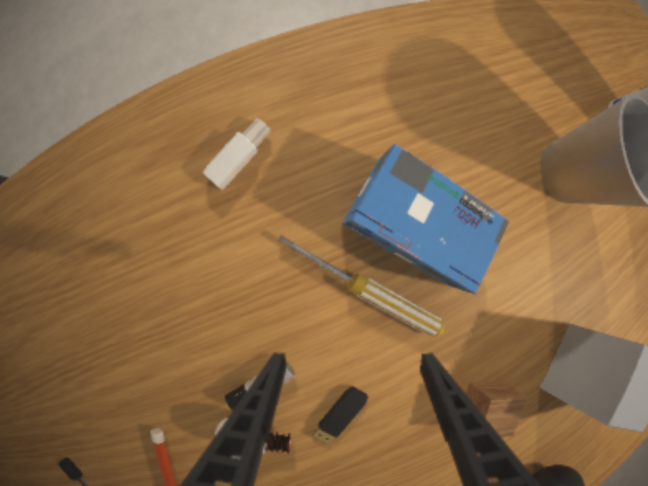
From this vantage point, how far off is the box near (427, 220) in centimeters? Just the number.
17.7

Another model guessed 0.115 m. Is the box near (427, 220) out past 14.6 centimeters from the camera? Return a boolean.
True

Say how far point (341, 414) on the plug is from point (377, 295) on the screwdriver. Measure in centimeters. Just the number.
8.9

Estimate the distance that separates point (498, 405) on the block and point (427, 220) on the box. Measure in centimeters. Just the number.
14.3

